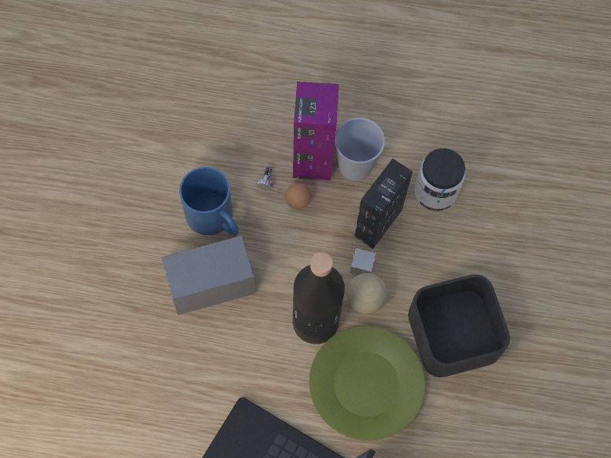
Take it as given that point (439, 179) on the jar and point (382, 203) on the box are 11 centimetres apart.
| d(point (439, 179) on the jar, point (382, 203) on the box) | 11 centimetres |
